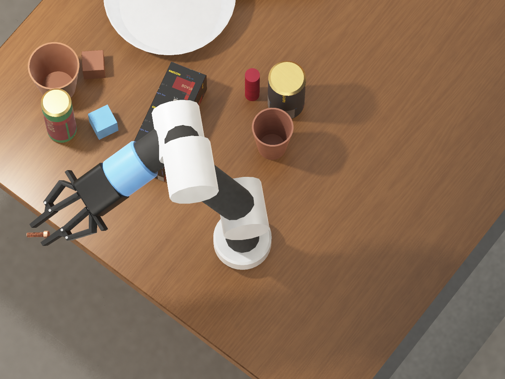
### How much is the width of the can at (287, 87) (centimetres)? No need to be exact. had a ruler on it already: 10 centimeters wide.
The physical width of the can at (287, 87) comes out to 10 centimeters.

